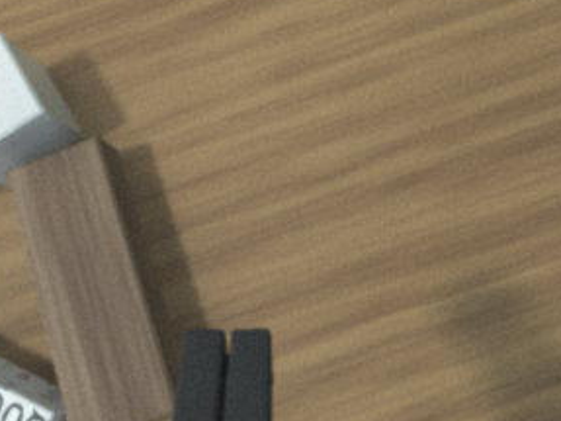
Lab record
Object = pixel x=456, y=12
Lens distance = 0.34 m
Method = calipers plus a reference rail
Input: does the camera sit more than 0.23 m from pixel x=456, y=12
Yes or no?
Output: Yes.
